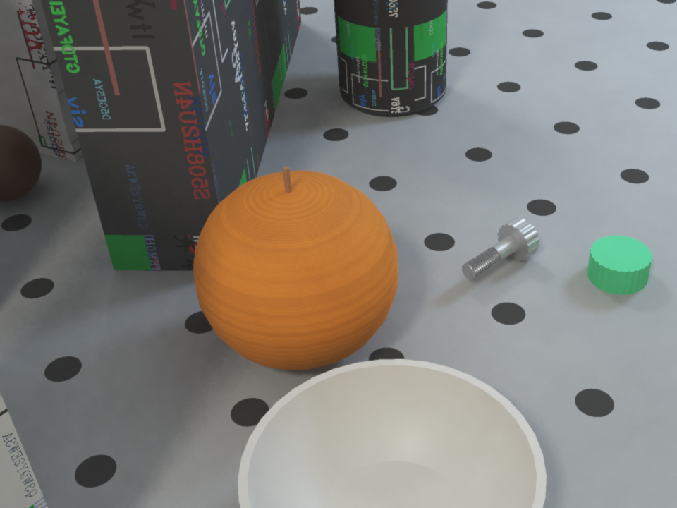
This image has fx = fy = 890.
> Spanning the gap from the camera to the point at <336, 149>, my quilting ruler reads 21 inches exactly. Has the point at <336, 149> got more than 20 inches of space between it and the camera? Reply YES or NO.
YES
